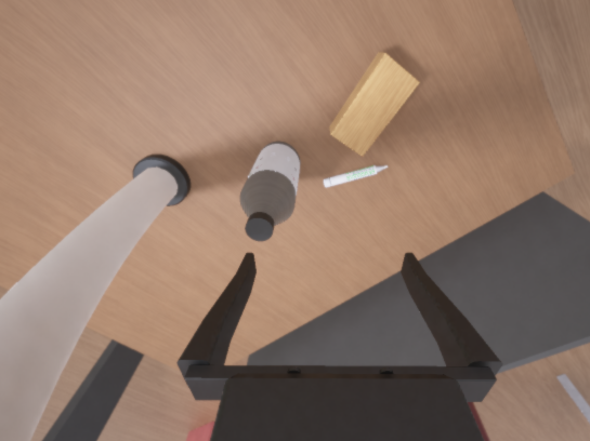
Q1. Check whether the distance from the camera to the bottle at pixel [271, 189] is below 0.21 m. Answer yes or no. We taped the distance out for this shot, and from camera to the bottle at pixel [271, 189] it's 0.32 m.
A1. No.

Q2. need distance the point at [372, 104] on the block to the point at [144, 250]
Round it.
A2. Straight line: 0.52 m.

